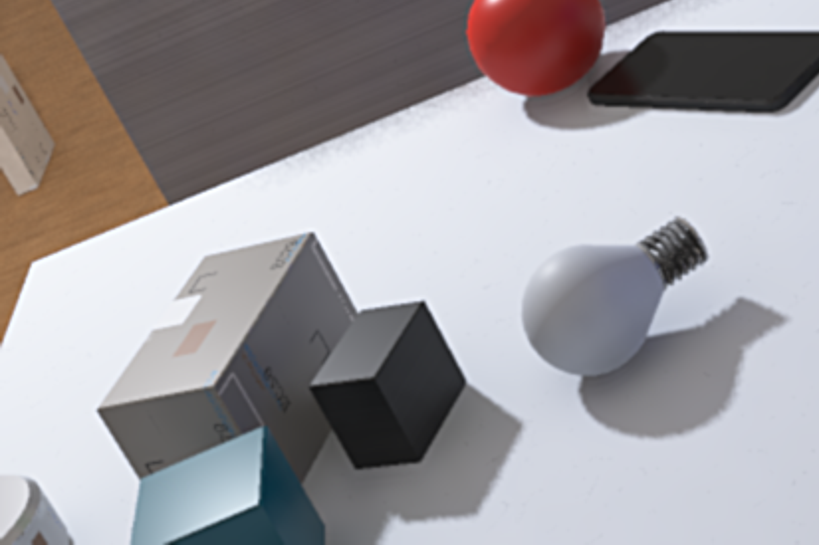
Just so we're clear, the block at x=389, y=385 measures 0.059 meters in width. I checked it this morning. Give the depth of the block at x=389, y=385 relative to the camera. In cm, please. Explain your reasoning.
Real size = 5.9 cm (your figure)
Edges: (327, 421), (450, 353)
Size in pixels = √((450 − 327)² + (421 − 353)²) = 141 px
Focal length ≈ 2030 px
Distance = focal length × real size / size in pixels = 2030 × 5.9 / 141 = 84.9 cm
